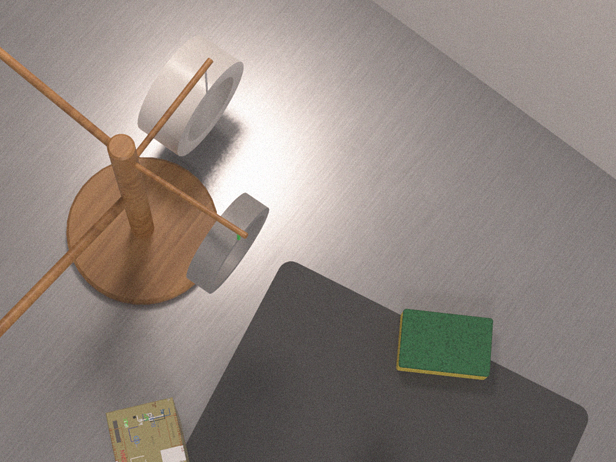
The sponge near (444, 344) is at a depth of 128 cm.
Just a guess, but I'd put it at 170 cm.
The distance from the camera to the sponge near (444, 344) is 128 cm.
